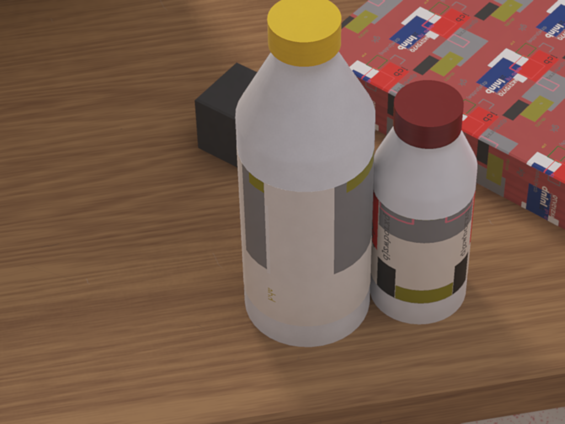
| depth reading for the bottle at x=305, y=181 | 70 centimeters |
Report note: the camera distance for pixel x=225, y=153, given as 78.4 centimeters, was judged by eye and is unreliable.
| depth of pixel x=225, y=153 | 85.9 centimeters |
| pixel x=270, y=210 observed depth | 71.8 centimeters |
